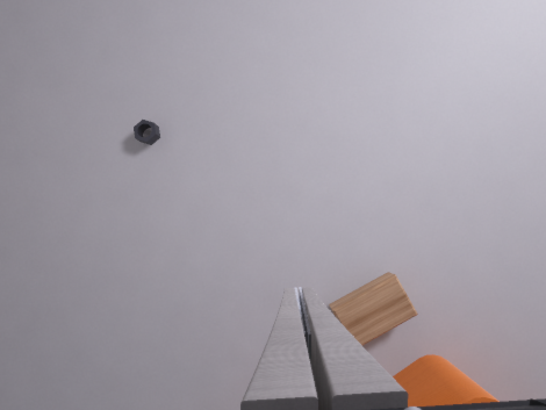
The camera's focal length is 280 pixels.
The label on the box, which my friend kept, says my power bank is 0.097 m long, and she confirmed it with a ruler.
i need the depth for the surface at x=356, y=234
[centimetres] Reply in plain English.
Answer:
It's about 20.5 cm away.
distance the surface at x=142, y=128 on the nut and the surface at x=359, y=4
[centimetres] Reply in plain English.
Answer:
Roughly 20.5 cm in a straight line.
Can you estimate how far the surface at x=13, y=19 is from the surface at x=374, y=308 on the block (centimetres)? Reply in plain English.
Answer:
roughly 36.8 cm
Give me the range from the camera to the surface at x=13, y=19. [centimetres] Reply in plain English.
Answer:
The surface at x=13, y=19 sits about 23.5 cm away.
